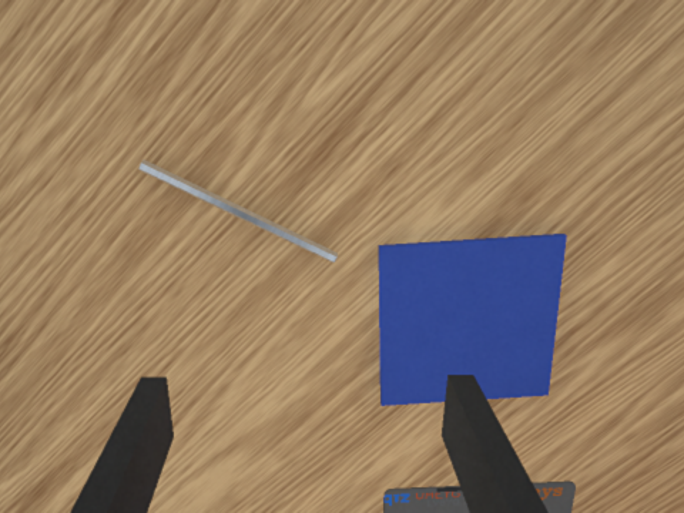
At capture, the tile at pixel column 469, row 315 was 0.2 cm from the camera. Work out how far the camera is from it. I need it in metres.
I think there's been a mix-up: it looks like 0.202 m, not 0.2 cm.

